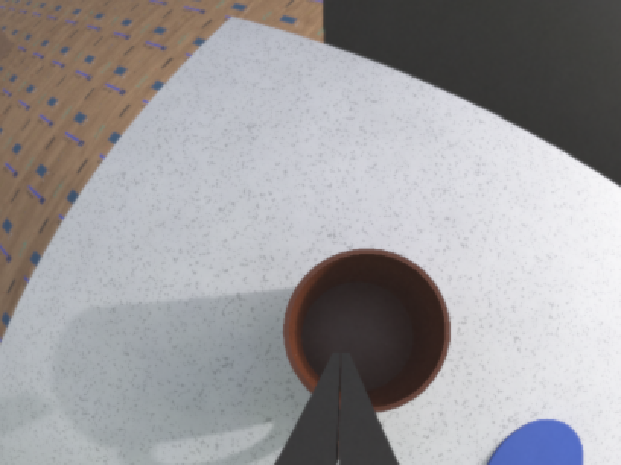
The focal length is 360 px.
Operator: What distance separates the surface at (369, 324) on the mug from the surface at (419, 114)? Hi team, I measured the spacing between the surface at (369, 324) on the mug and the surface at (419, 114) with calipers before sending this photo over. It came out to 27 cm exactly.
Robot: 27 cm
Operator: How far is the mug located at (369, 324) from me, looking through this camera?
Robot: 35 cm
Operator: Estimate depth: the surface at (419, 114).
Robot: 43.4 cm
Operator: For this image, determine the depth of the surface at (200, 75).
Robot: 47.7 cm
